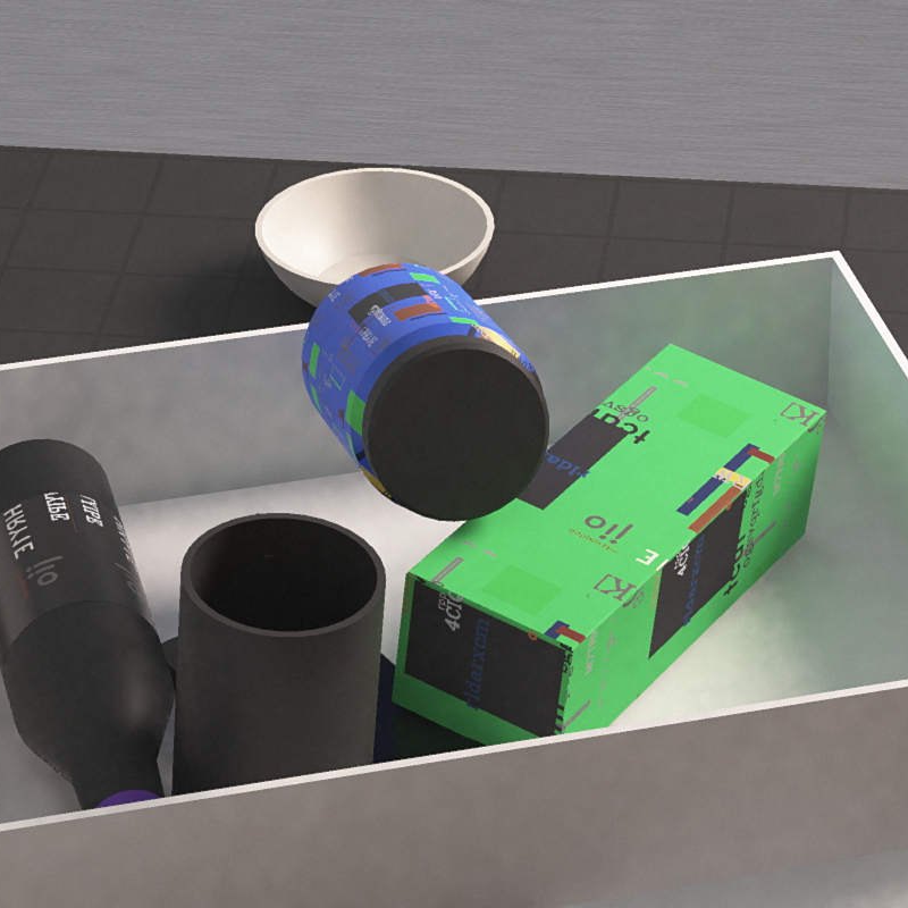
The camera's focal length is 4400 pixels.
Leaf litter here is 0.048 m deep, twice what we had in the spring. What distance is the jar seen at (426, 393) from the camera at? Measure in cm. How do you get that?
True size ≈ 7.3 cm
Opposite edges: (354, 459), (496, 325)
Apparent size = √((496 − 354)² + (459 − 325)²) = 195 px
Depth = focal length × true size / apparent size = 4400 × 7.3 / 195 = 164.7 cm
